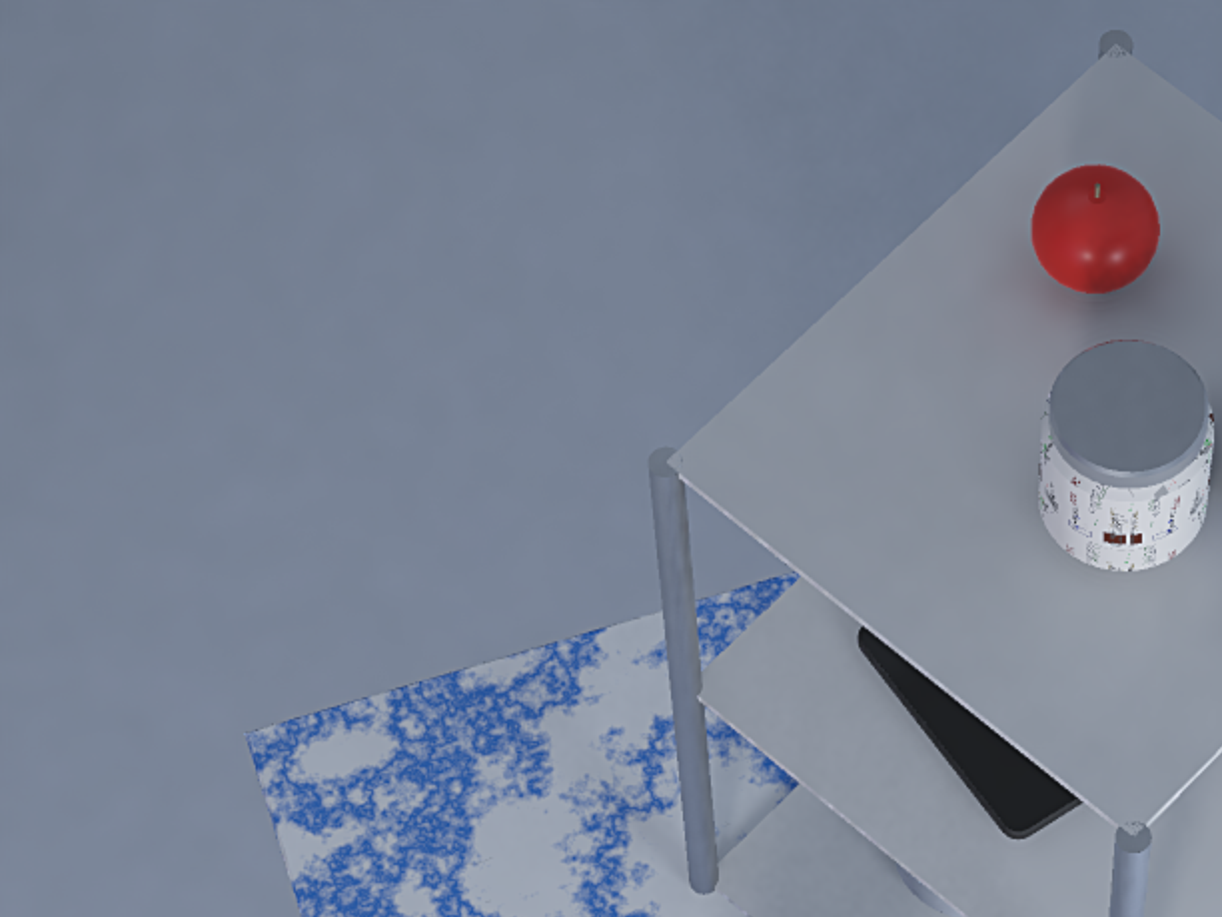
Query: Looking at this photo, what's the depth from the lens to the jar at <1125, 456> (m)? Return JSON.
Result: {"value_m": 2.45}
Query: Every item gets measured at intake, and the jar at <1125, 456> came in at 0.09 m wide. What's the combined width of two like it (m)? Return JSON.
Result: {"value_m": 0.18}
